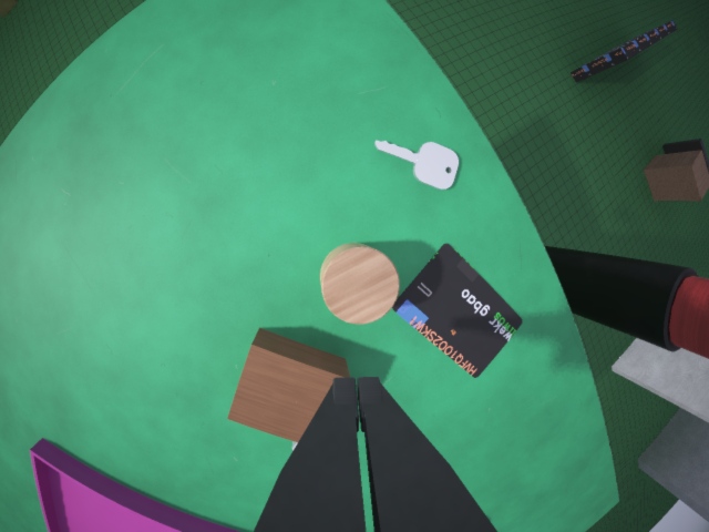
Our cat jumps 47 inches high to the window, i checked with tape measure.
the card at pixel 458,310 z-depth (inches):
8.4
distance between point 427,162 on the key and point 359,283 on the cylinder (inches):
3.4
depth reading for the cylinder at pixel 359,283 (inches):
6.6
